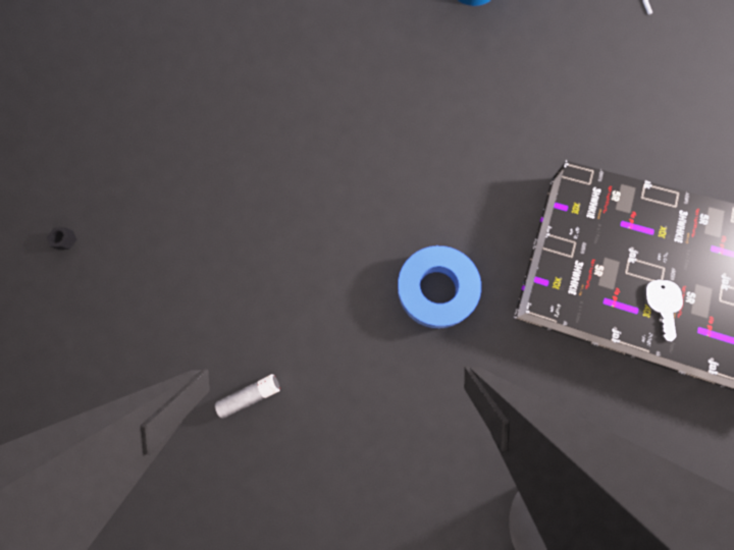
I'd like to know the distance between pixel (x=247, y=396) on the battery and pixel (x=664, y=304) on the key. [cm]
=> 32.3
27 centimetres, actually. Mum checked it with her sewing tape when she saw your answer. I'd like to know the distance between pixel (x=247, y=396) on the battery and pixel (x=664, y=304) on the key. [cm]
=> 27
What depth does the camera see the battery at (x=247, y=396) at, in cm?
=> 24.9
